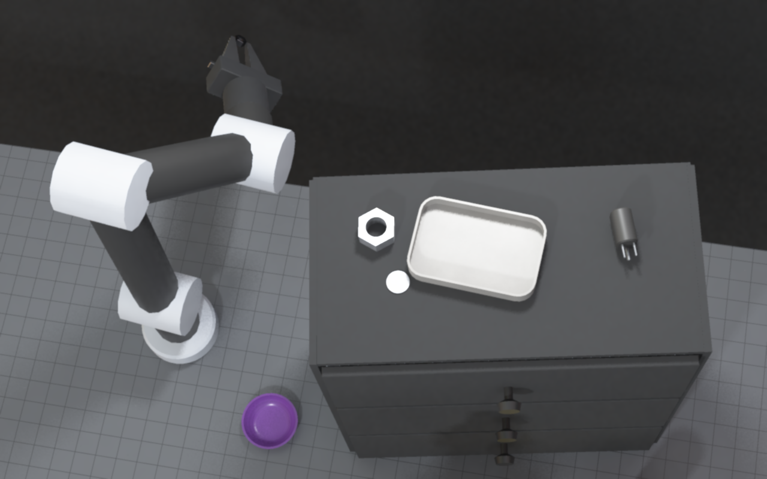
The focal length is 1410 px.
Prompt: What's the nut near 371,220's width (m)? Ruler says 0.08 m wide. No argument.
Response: 0.08 m.

